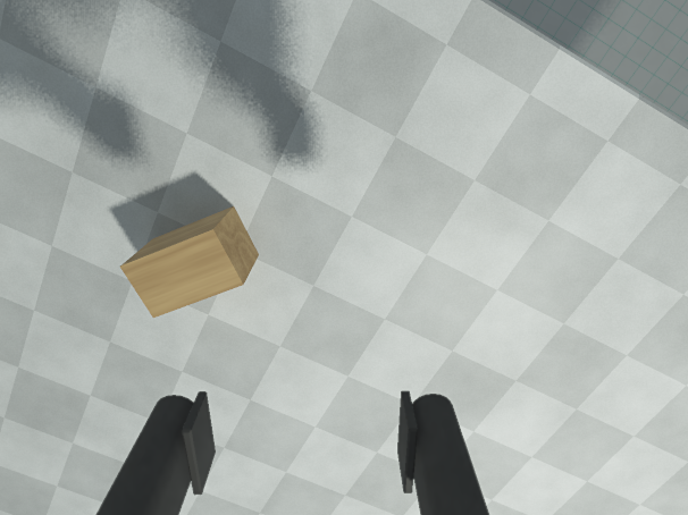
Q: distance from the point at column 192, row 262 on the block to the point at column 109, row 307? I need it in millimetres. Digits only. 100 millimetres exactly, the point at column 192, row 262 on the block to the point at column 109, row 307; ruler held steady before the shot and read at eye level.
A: 100
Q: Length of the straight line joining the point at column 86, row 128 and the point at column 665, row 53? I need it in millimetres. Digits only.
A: 1244
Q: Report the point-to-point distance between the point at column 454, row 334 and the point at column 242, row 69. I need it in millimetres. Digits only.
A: 203
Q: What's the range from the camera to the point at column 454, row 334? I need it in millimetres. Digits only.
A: 291
